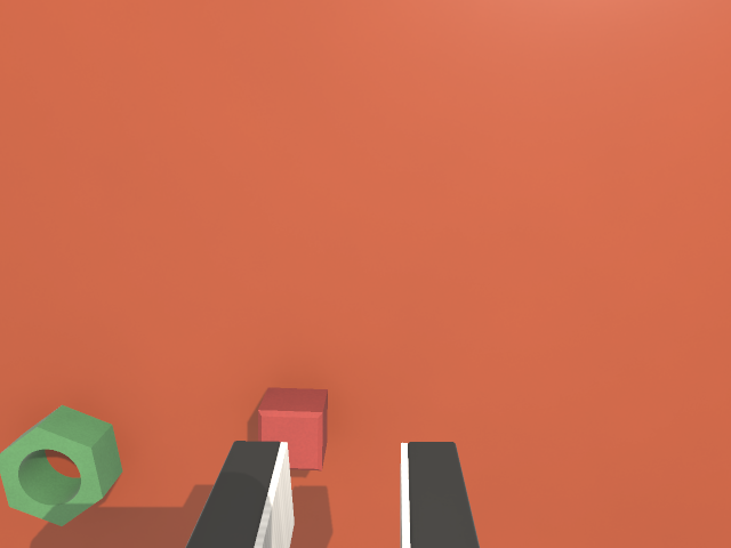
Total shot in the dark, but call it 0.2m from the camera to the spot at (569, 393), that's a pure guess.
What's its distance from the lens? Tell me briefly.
Roughly 0.22m from the viewpoint.
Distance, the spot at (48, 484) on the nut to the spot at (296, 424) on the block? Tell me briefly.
~0.095m
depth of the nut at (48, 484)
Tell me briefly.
0.226m or so.
